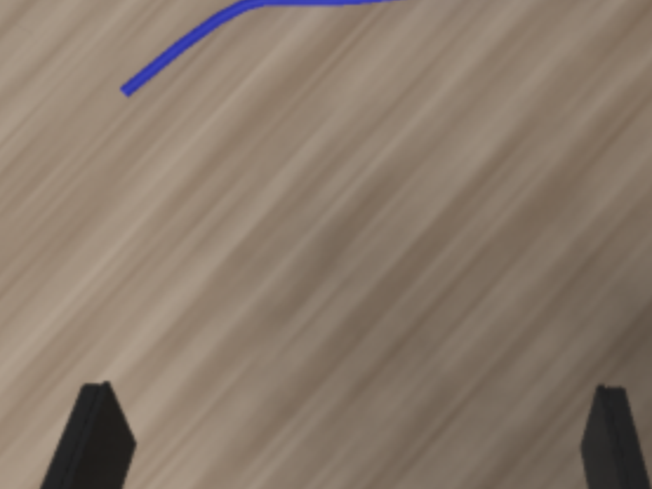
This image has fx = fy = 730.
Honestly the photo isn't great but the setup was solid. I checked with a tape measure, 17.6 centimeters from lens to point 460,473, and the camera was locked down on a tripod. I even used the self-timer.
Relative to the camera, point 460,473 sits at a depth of 17.6 centimeters.
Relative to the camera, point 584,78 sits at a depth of 18 centimeters.
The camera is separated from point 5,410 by 20.8 centimeters.
